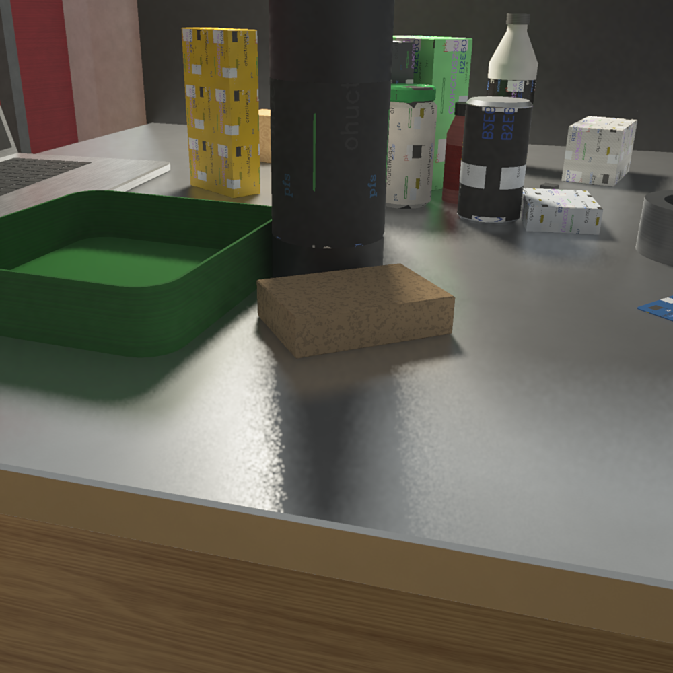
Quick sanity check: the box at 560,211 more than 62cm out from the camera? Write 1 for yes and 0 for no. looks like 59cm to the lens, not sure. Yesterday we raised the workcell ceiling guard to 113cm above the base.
1
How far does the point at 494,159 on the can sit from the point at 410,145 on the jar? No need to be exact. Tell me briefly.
roughly 10cm
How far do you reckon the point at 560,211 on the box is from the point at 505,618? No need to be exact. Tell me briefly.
Around 79cm, point to point.
